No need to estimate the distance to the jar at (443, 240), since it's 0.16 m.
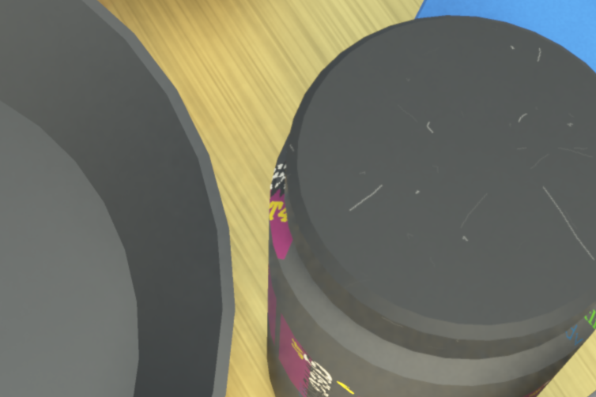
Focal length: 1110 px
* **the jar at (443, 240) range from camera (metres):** 0.16
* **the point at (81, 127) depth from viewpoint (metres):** 0.266
